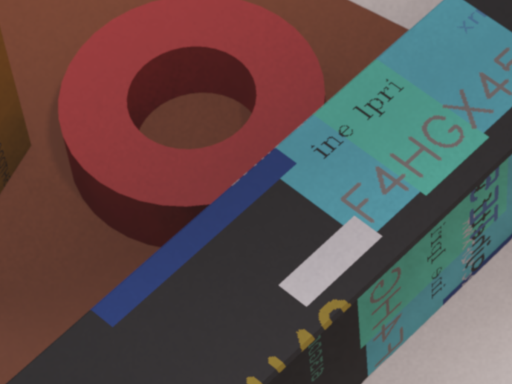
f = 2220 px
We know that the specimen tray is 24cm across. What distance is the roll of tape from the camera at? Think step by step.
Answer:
Actual size ≈ 6.6 cm
Endpoints: (75, 185), (273, 12)
Size in pixels = √((273 - 75)² + (185 - 12)²) = 263 px
Distance from the camera = focal length · actual size / size in pixels = 2220 · 6.6 / 263 = 55.7 cm
